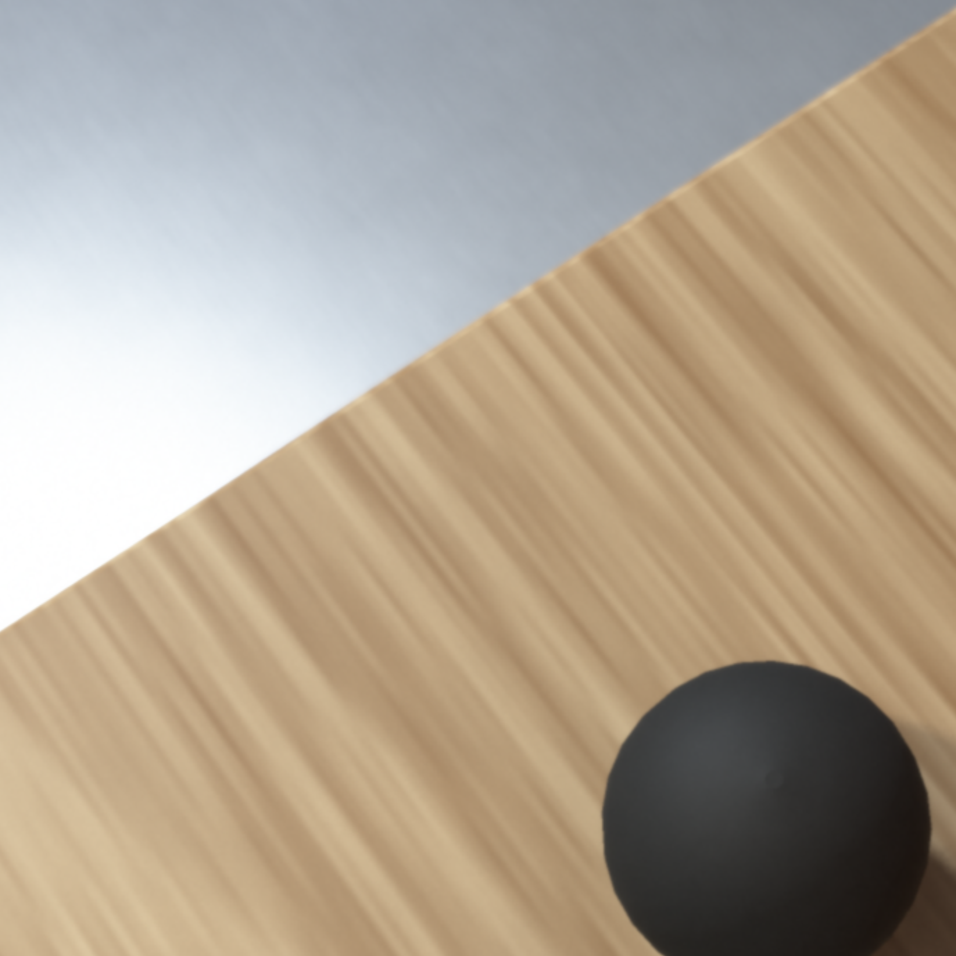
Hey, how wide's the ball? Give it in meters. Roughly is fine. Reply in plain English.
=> It measures about 0.04 m.
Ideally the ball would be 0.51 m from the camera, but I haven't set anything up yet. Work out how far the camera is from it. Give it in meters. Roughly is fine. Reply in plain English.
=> The ball sits about 0.28 m away.
